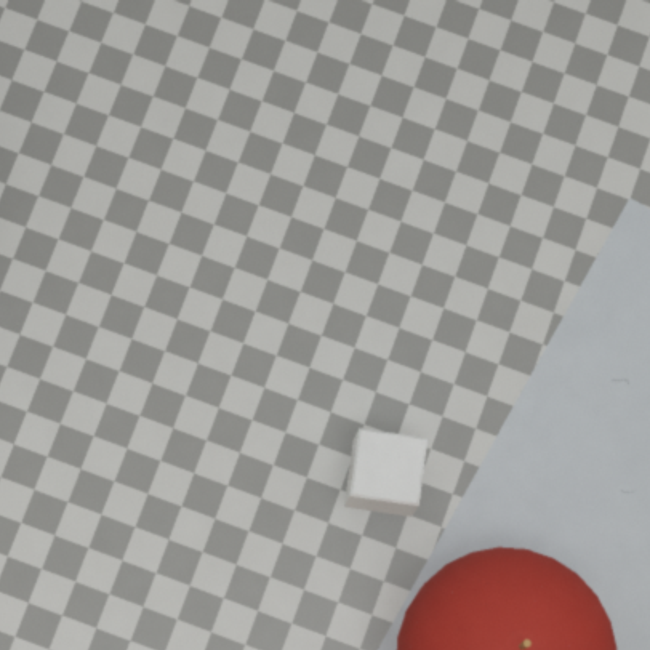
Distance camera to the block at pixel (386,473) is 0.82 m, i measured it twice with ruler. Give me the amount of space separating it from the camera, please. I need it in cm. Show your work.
Distance from the camera = 82.0 cm, as given
No estimate is needed, so the answer is 82.0 cm.
